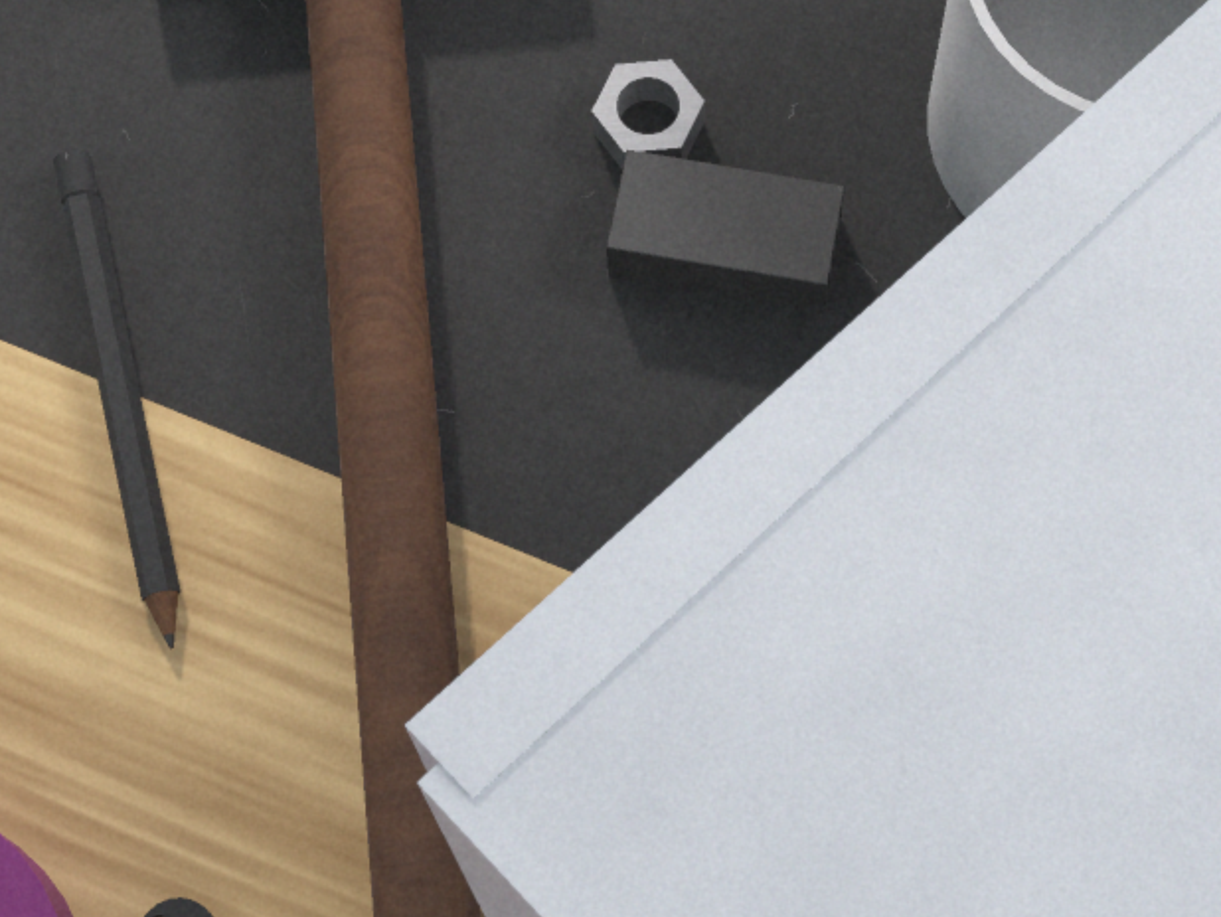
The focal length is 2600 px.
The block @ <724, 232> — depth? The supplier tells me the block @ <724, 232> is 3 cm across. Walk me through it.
Real size = 3.0 cm, as given
Opposite edges: (713, 293), (734, 168)
Apparent size = sqrt((734 - 713)^2 + (293 - 168)^2) = 127 px
Distance from the camera = focal length * real size / apparent size = 2600 * 3.0 / 127 = 61.4 cm
